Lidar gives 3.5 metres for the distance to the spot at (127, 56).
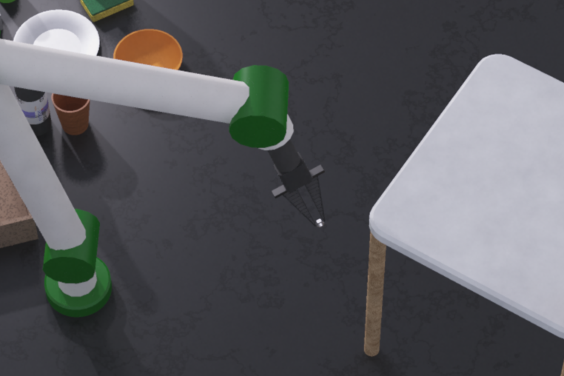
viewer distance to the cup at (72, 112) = 3.36 metres
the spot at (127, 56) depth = 3.5 metres
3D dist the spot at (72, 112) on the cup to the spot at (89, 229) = 0.29 metres
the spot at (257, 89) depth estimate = 2.86 metres
